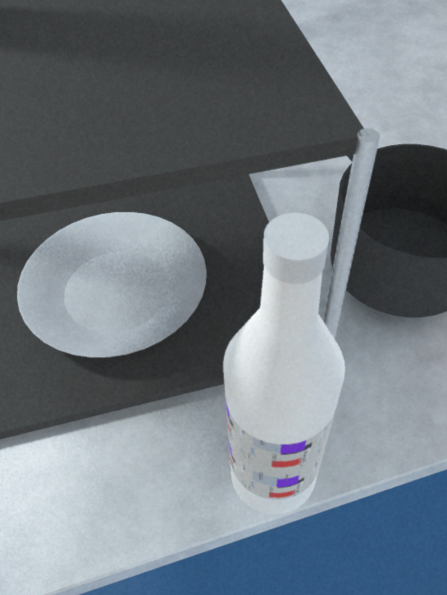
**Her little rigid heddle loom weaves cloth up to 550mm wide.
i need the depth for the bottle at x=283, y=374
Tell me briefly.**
About 314mm from the camera.

